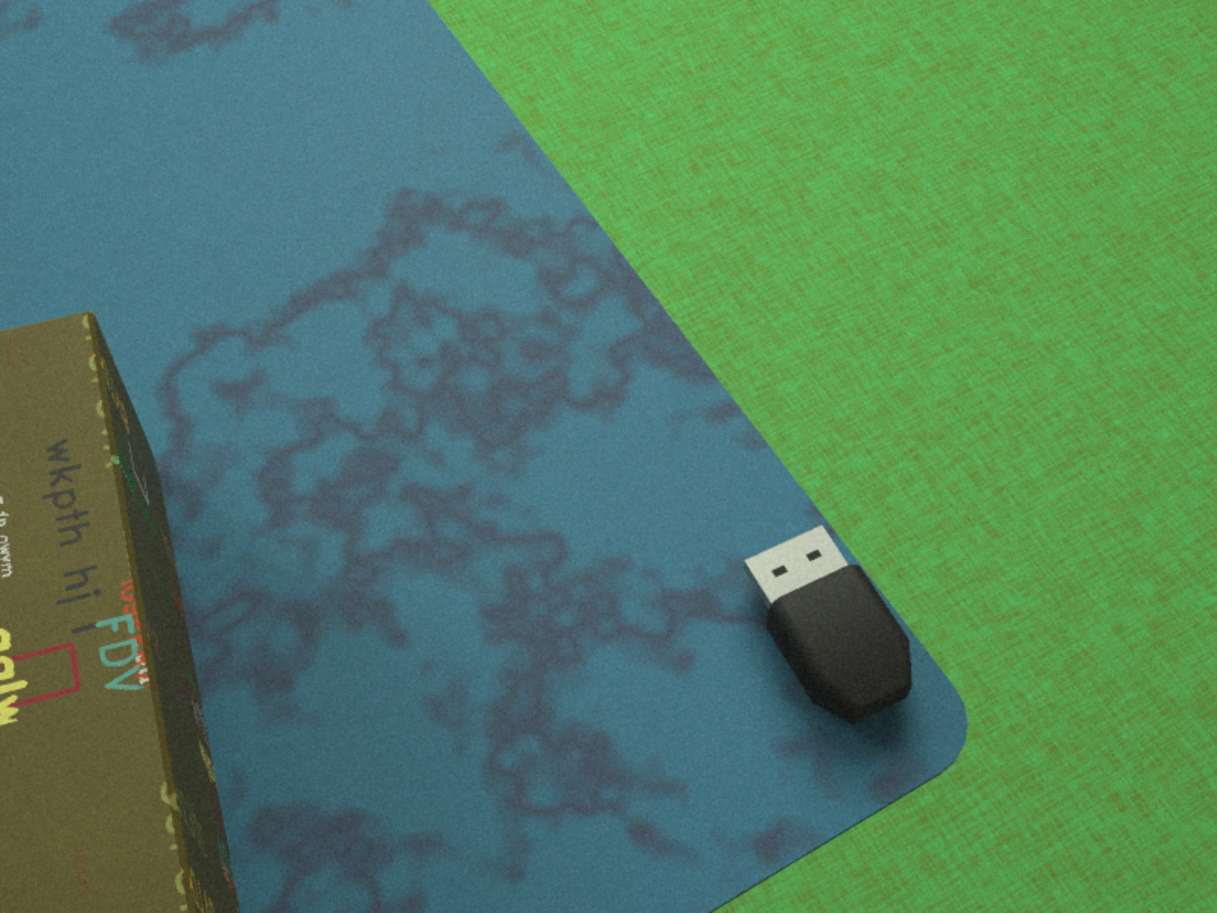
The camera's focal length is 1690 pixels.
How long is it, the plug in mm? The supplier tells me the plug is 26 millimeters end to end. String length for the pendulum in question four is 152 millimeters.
26 millimeters
